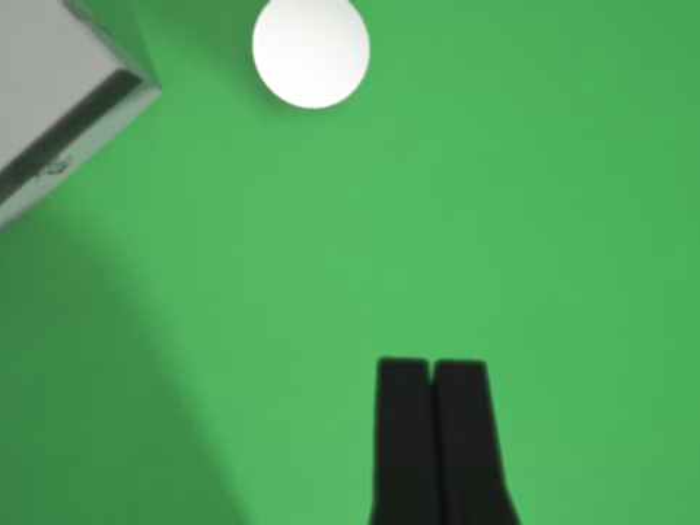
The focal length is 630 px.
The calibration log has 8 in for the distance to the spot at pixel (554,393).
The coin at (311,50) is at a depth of 6.7 in.
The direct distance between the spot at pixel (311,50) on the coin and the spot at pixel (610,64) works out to 3.6 in.
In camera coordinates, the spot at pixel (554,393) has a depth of 8 in.
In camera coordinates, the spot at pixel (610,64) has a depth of 7.3 in.
